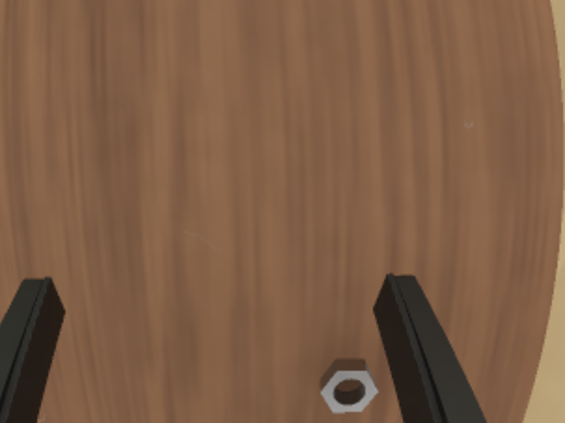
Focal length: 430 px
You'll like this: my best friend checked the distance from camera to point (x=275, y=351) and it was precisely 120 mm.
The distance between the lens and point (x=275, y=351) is 120 mm.
